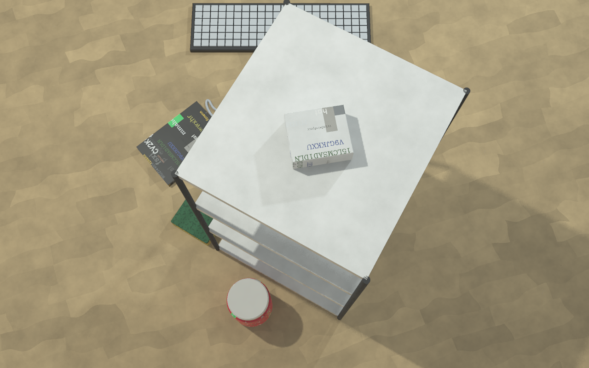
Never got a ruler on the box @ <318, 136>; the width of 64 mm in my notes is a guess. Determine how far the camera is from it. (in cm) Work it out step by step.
True size ≈ 8.5 cm
Edge pixels: (288, 141), (348, 131)
Size in the image = √((348 − 288)² + (141 − 131)²) = 61 px
Focal length ≈ 630 px
Depth = focal length × true size ÷ size in the image = 630 × 8.5 ÷ 61 = 87.8 cm
